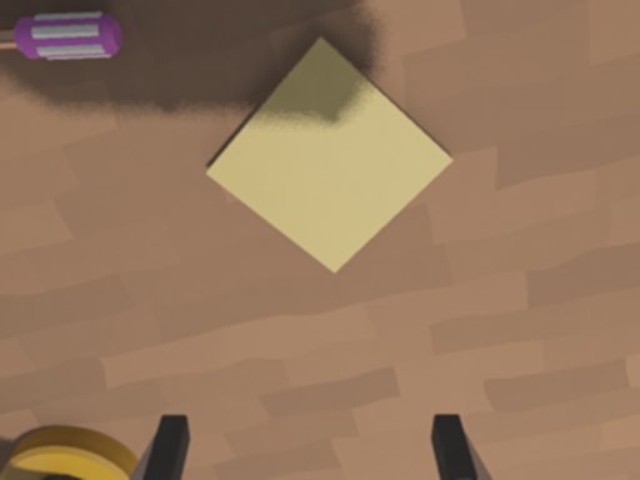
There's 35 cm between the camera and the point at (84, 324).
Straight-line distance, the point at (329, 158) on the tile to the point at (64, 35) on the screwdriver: 13 cm.
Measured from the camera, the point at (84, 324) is 35 cm away.
